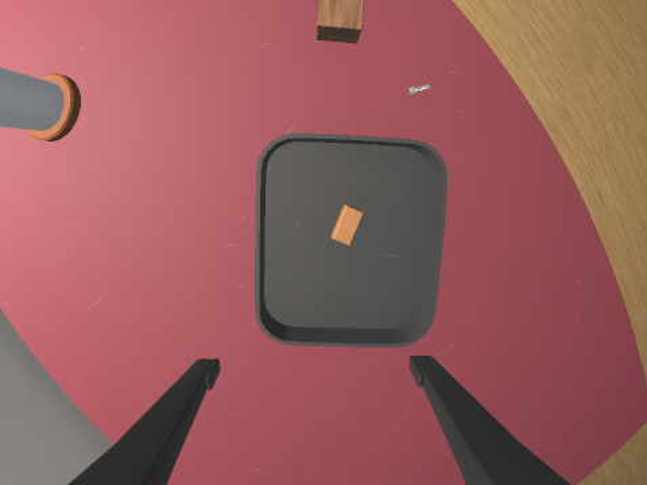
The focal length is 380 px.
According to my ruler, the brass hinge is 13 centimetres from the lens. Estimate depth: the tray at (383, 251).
I'd estimate 42.8 centimetres.

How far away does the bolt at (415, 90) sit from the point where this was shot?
I'd estimate 39.1 centimetres.

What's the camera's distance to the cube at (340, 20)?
Looks like 34.1 centimetres.

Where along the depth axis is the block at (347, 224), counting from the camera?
39.4 centimetres or so.

